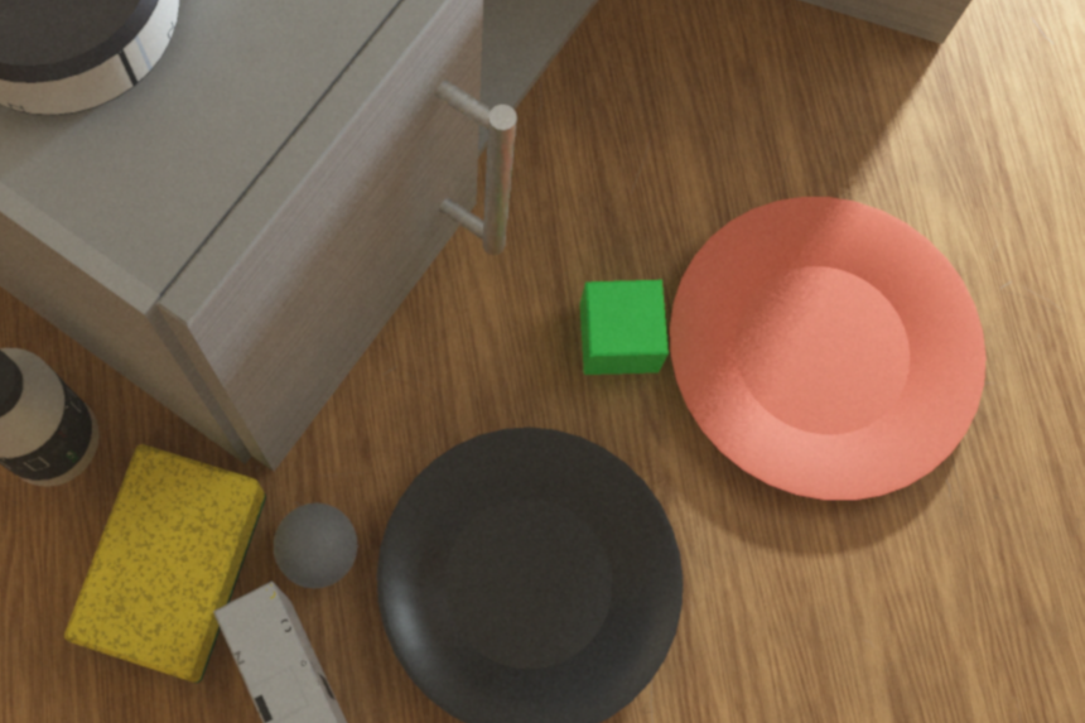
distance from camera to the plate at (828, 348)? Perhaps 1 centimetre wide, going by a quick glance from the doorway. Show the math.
Real size ≈ 15.6 cm
Edges: (671, 348), (983, 348)
Size in pixels = 983 - 671 = 312 px
Focal length ≈ 1500 px
Depth = focal length · real size / size in pixels = 1500 · 15.6 / 312 = 75.0 cm
